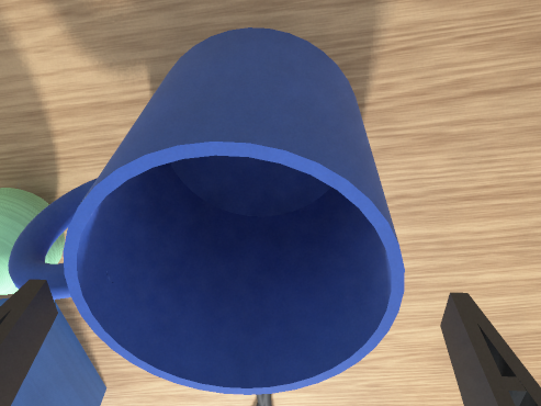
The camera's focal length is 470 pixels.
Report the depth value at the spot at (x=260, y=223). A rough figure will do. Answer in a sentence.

The spot at (x=260, y=223) sits 20 cm from the camera.

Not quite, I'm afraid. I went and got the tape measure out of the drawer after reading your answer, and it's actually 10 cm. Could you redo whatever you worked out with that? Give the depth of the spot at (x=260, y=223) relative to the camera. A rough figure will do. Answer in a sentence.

Measured from the camera, the spot at (x=260, y=223) is 10 cm away.

